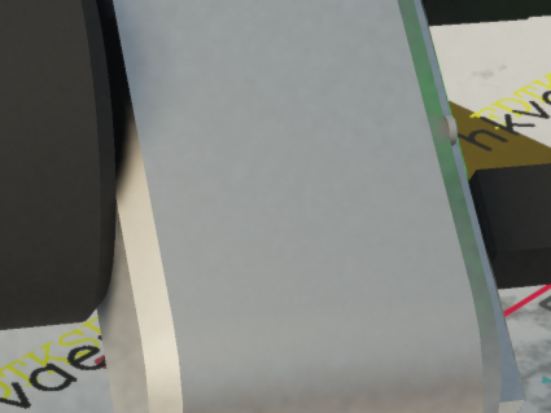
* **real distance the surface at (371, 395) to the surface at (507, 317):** 25.5 cm
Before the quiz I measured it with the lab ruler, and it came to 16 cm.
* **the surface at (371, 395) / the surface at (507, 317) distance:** 16 cm
